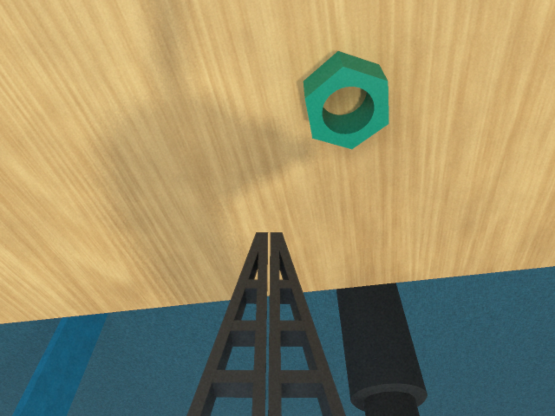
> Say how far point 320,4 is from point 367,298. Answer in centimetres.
Around 39.8 cm.
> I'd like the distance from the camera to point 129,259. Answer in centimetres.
Maybe 28.3 cm.
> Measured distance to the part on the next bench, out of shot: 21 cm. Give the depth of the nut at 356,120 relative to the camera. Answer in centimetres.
18.7 cm.
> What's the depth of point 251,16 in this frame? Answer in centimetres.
It's about 16.3 cm away.
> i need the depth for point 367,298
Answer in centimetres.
Roughly 48 cm from the viewpoint.
